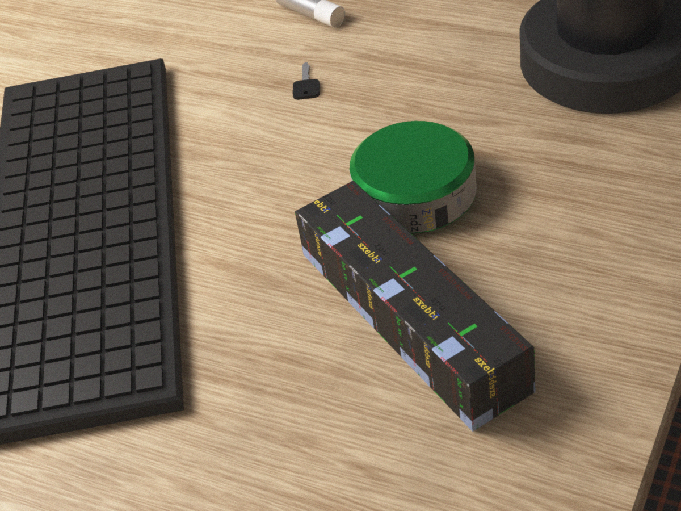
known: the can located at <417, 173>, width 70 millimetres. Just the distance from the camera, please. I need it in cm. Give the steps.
Real size: about 7.0 cm (your figure)
Opposite edges: (376, 131), (467, 211)
Size in pixels = sqrt((467 - 376)^2 + (211 - 131)^2) = 121 px
Focal length: about 1210 px
Distance from the camera = focal length * real size / size in pixels = 1210 * 7.0 / 121 = 70.0 cm
